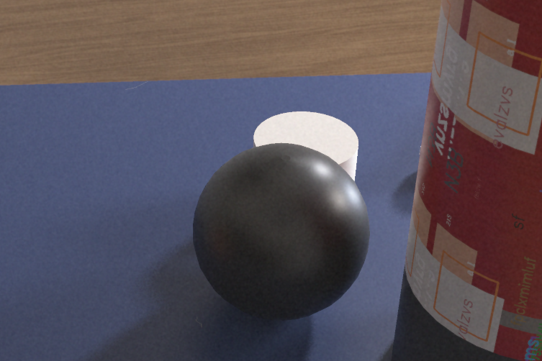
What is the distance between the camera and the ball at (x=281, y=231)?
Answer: ~0.362 meters.
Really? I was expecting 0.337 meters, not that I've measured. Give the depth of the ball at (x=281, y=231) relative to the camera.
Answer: ~0.362 meters.
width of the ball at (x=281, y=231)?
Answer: ~0.055 meters.
